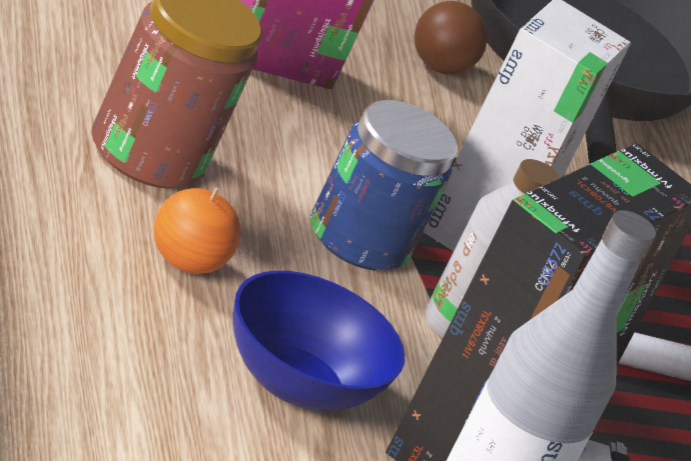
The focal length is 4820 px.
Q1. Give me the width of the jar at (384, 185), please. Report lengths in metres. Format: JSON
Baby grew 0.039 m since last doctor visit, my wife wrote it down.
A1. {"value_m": 0.08}

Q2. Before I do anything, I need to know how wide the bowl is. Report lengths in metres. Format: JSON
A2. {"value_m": 0.12}

